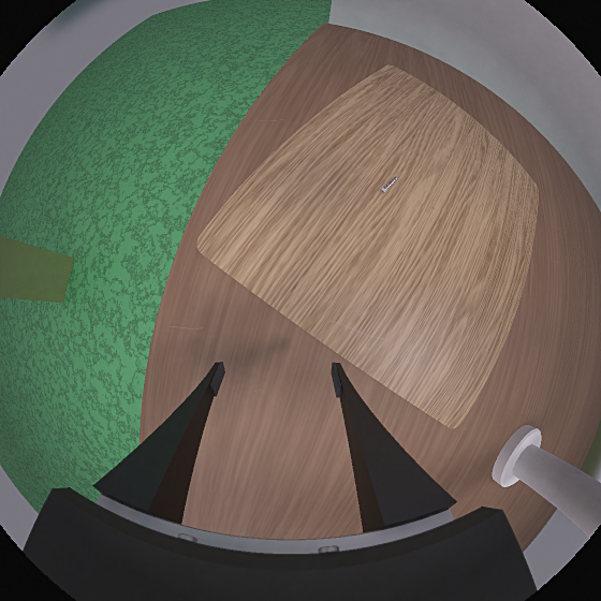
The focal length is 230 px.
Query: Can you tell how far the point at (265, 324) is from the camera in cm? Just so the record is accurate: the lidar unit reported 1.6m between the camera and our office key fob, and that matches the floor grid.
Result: 17.4 cm
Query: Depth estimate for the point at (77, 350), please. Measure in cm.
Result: 92.5 cm
